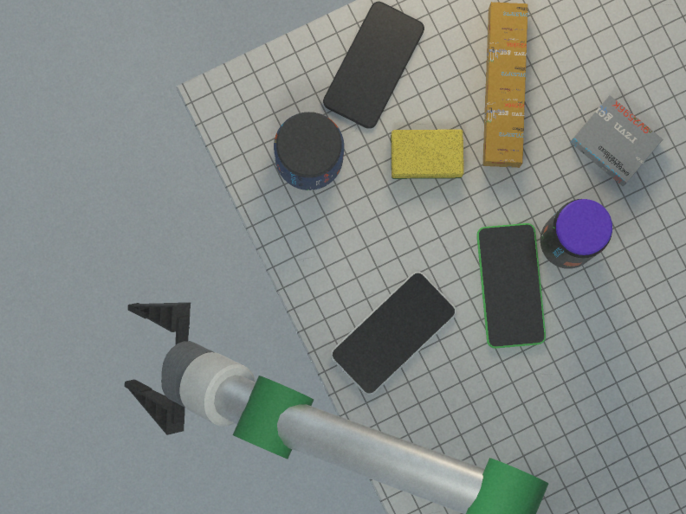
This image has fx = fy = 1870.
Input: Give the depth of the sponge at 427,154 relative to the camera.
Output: about 7.5 ft
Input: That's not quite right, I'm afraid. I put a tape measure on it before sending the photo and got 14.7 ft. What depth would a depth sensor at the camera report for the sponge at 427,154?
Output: 14.7 ft
